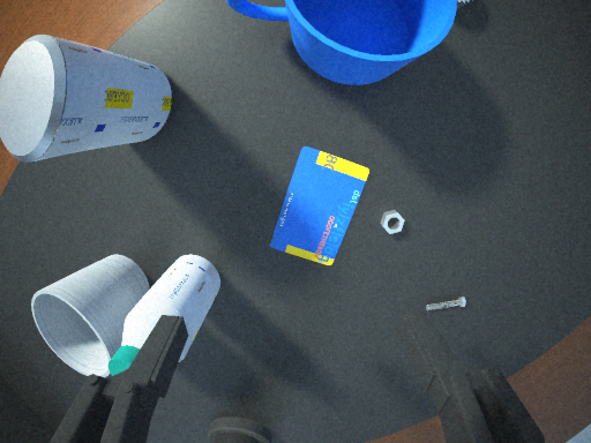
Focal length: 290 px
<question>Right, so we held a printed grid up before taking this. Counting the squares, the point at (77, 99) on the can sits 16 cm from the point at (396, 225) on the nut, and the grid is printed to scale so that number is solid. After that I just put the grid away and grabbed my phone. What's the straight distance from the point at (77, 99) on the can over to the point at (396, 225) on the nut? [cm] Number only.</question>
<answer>16</answer>
